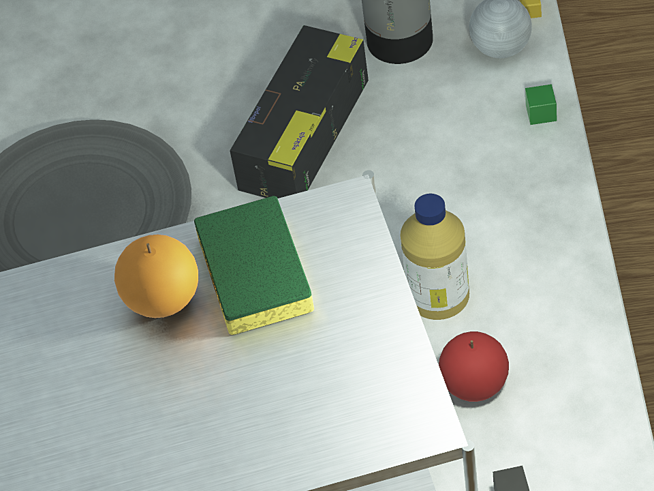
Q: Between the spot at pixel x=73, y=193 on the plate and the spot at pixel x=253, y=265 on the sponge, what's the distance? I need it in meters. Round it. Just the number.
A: 0.6
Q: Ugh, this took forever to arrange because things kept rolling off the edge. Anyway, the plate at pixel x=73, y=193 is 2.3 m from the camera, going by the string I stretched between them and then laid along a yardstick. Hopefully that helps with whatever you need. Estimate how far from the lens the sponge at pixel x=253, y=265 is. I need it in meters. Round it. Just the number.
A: 1.8
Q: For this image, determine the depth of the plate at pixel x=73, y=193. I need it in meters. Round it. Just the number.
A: 2.3
